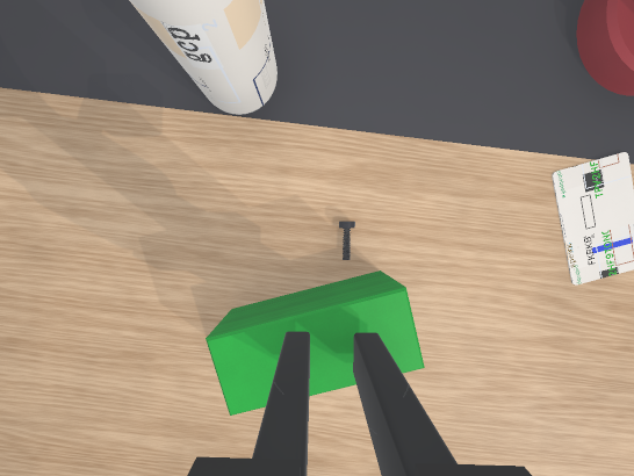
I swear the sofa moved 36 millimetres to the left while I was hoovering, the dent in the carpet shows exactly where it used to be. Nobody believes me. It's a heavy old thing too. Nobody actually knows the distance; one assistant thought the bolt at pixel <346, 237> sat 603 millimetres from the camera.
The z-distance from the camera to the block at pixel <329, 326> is 144 millimetres.
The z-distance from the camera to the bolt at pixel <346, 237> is 190 millimetres.
